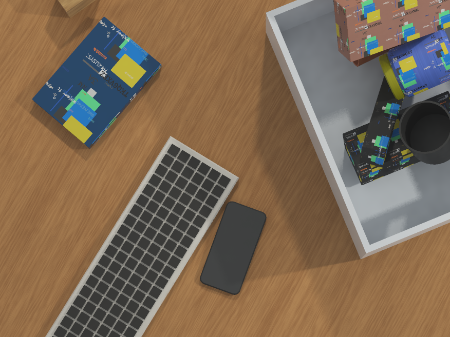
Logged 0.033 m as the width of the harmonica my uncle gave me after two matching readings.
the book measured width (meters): 0.12
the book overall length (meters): 0.18
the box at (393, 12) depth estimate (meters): 2.74
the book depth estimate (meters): 2.92
